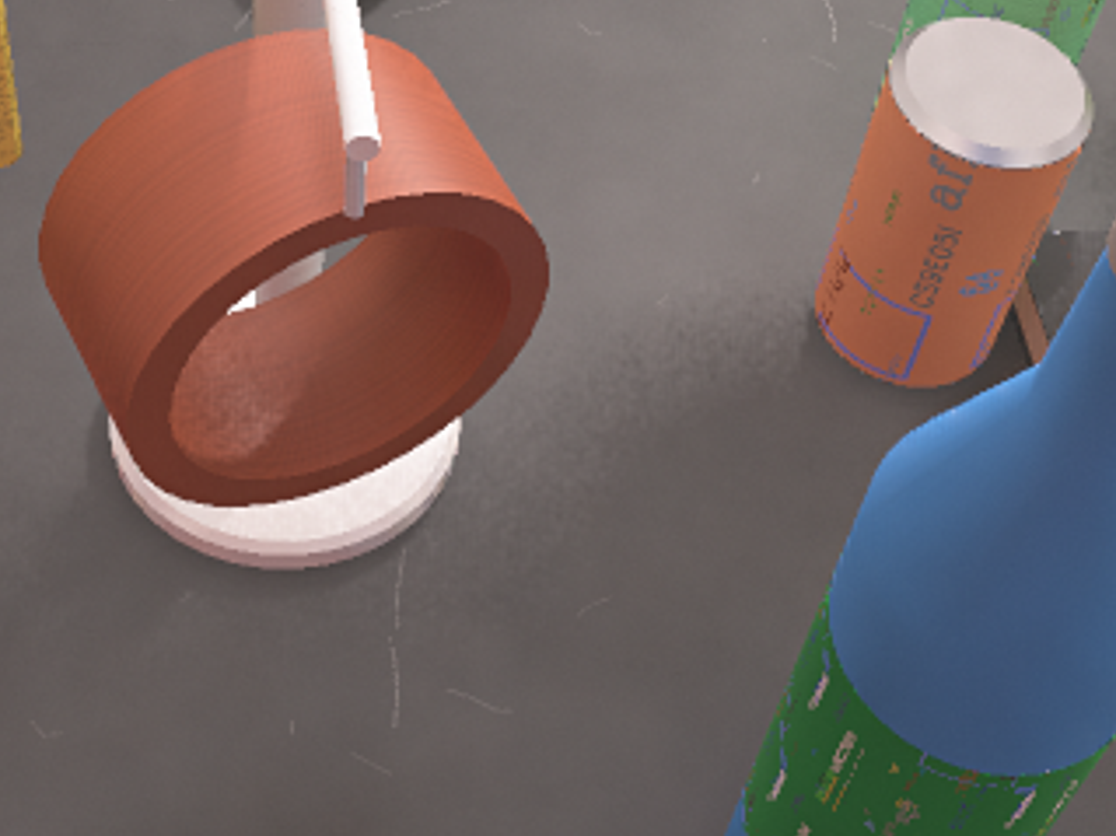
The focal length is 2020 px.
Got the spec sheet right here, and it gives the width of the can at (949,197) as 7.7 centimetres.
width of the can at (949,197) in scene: 7.7 centimetres
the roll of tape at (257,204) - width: 11 centimetres
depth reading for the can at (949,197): 77.5 centimetres
